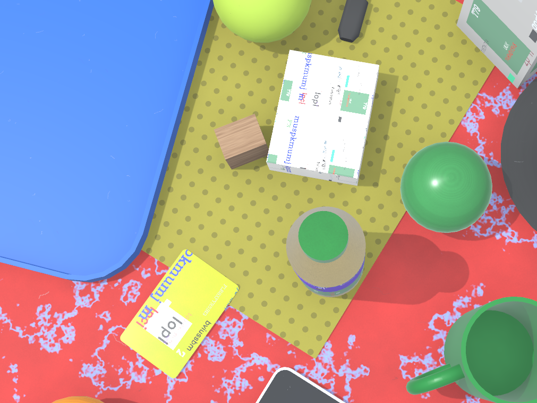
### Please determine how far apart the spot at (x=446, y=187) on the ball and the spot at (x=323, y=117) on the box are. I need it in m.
0.114 m.

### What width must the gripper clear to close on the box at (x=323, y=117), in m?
0.07 m.

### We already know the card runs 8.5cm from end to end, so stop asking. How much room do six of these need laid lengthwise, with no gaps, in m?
0.51 m.

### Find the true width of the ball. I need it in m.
0.064 m.

